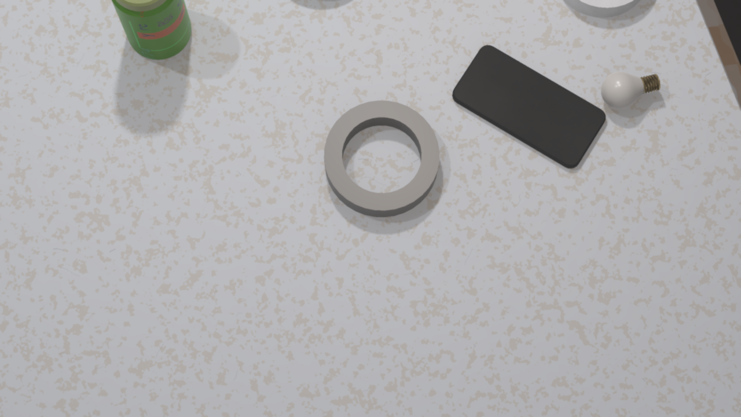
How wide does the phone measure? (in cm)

7

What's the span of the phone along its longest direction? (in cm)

14

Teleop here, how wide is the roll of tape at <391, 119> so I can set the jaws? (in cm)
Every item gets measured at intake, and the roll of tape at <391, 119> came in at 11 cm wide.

11

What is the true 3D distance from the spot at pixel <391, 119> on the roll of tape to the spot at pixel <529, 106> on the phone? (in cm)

14

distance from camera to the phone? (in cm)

134

